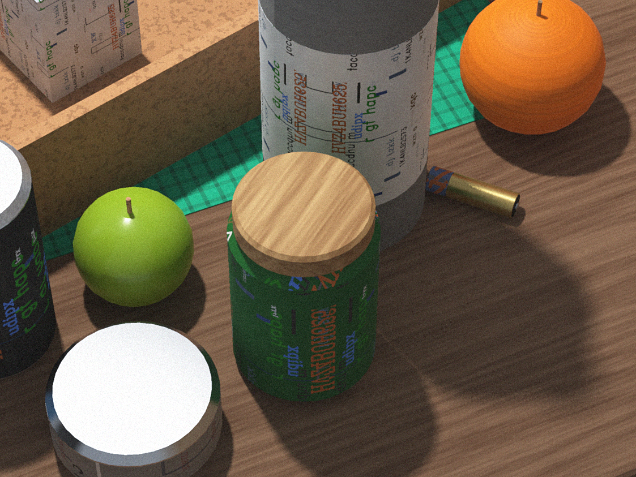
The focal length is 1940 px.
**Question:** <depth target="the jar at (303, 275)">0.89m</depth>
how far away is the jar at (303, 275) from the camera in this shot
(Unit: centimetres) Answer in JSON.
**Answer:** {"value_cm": 89}

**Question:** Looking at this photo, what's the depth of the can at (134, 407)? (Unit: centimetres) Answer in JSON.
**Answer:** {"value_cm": 92.9}

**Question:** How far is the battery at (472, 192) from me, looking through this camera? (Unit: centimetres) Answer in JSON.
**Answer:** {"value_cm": 104.3}

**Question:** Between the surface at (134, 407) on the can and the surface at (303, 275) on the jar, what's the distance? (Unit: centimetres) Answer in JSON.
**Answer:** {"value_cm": 11.1}

